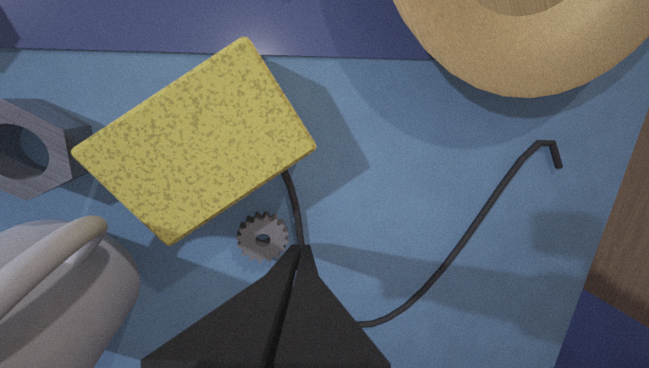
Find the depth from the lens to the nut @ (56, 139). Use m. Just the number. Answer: 0.117
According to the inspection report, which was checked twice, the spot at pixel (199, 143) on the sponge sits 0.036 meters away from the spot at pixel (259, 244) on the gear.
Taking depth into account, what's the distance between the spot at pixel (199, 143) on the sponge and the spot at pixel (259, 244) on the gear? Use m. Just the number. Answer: 0.036
